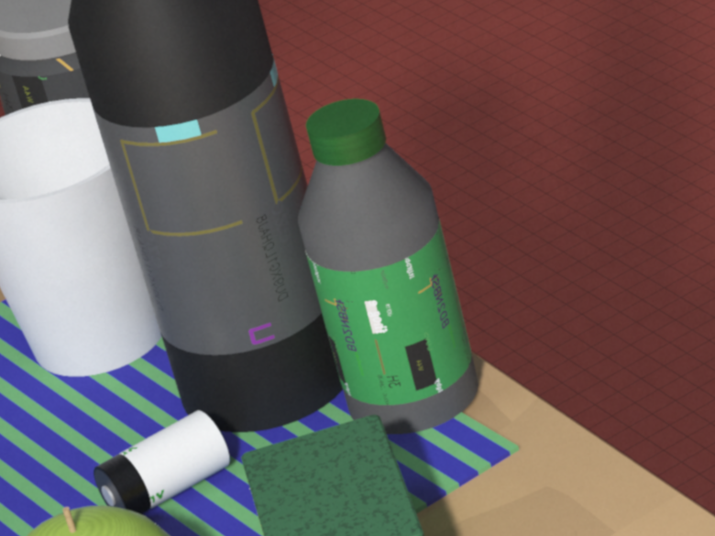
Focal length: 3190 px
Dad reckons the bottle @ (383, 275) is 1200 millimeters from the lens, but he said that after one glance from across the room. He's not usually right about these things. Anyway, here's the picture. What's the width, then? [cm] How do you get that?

Depth ≈ 128.7 cm
Opposite edges: (314, 283), (446, 248)
Apparent size = √((446 − 314)² + (283 − 248)²) = 137 px
Actual size = depth × apparent size ÷ focal length = 128.7 × 137 ÷ 3190 = 5.5 cm
